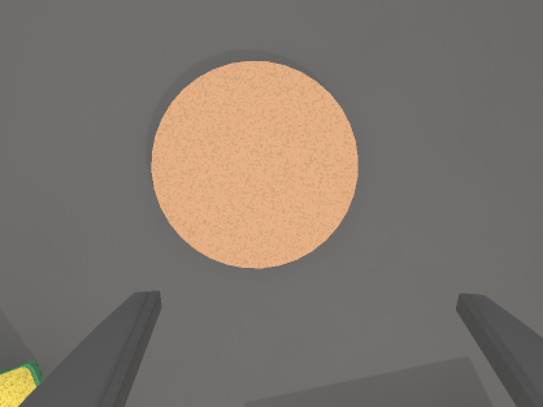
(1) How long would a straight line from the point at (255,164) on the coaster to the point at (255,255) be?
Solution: Close to 0.041m.
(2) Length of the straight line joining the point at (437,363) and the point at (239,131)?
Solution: It comes to 0.142m.
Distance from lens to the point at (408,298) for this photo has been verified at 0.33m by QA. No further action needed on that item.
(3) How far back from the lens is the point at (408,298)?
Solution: Depth: 0.33m.
